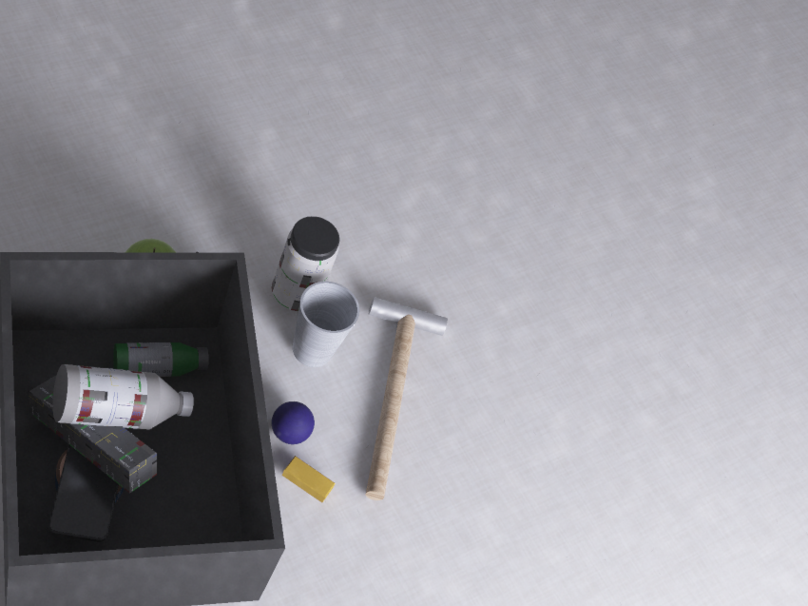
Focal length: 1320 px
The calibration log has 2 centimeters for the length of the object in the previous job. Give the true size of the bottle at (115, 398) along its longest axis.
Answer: 17 centimeters
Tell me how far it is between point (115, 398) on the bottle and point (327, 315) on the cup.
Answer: 36 centimeters
